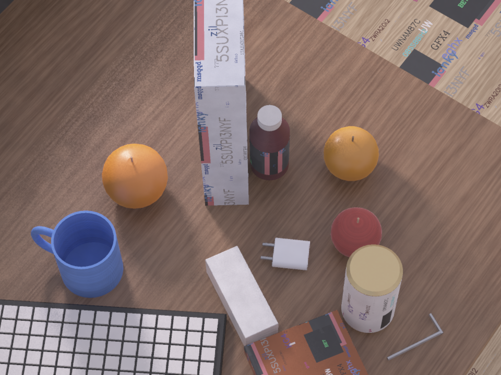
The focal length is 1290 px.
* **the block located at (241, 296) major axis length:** 12 cm
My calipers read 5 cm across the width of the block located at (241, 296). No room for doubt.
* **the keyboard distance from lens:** 160 cm
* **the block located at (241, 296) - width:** 5 cm
